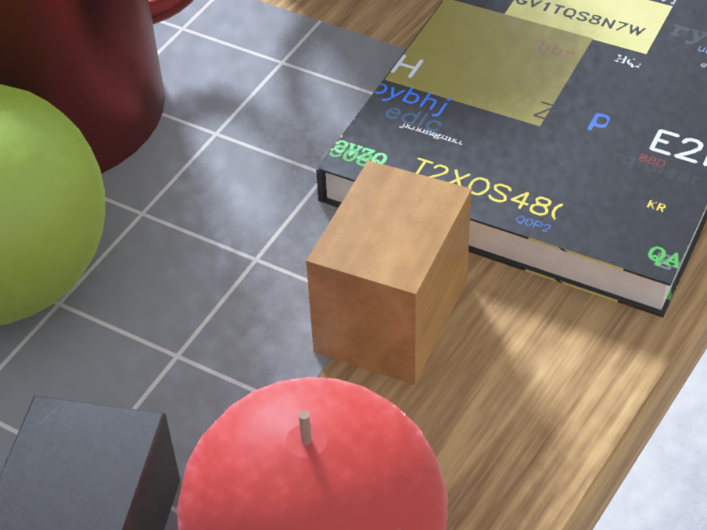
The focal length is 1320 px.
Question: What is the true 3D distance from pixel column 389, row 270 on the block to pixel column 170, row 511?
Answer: My estimate is 0.091 metres.

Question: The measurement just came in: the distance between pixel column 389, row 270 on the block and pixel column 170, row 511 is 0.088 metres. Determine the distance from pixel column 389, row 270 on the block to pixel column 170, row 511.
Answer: No need to estimate: it's 0.088 metres.

